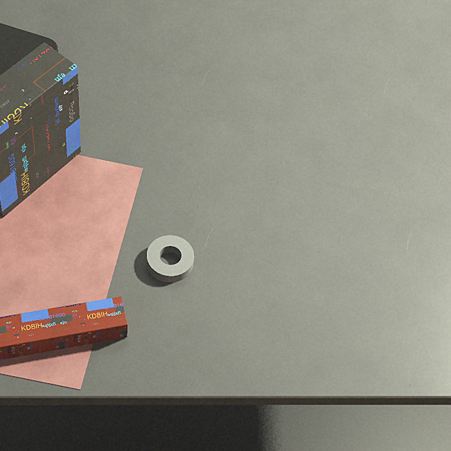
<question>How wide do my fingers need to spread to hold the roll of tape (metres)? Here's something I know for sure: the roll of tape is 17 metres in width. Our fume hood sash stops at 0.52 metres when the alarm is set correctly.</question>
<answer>I think there's been a mix-up: it looks like 0.07 metres, not 17 metres.</answer>
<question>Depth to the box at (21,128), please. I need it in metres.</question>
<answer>1.47 metres</answer>
